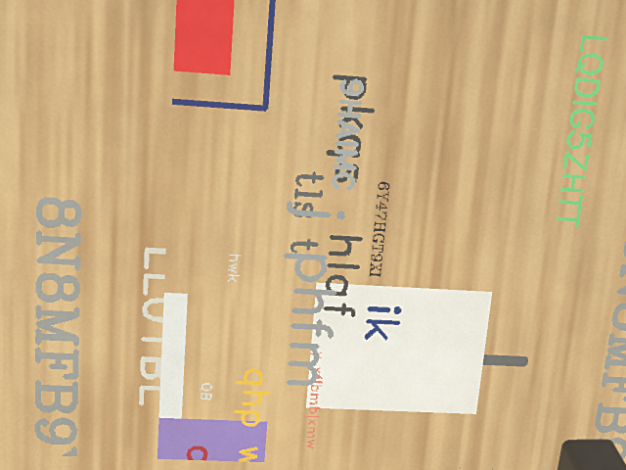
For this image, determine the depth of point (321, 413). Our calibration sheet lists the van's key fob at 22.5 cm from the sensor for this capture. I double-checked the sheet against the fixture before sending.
Approx. 20.4 cm.

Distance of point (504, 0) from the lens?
Approx. 18.7 cm.

